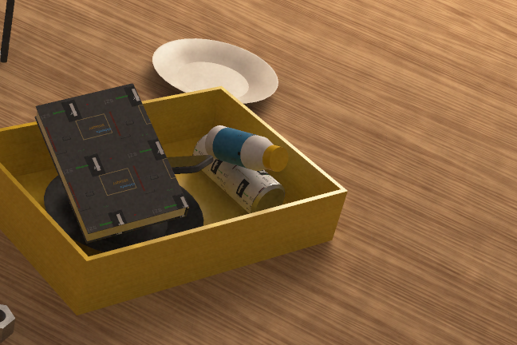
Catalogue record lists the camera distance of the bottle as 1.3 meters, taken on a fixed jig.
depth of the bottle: 1.3 meters
